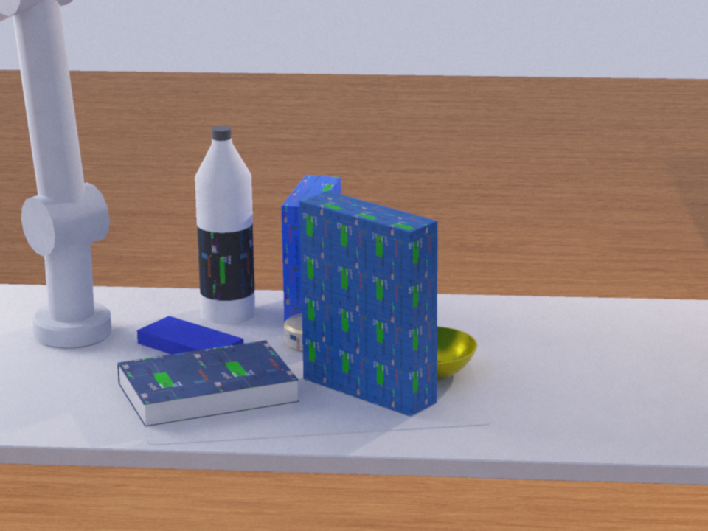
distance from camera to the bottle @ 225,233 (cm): 315
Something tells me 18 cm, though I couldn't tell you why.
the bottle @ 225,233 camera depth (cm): 315
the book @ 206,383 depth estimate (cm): 290
